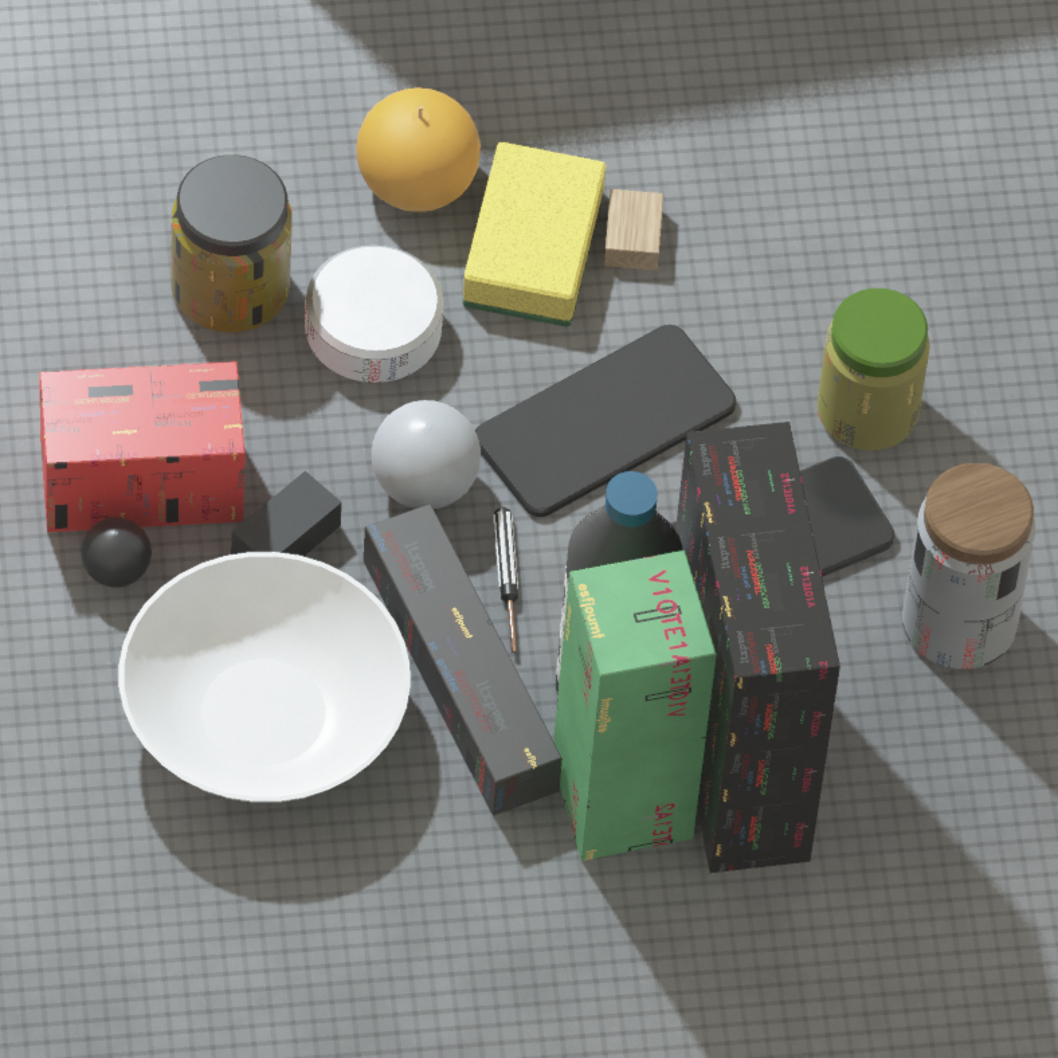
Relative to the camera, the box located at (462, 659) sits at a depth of 4.56 m.
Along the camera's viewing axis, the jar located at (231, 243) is 4.64 m out.
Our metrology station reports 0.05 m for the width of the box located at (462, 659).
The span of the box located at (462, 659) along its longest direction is 0.19 m.
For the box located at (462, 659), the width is 0.05 m.
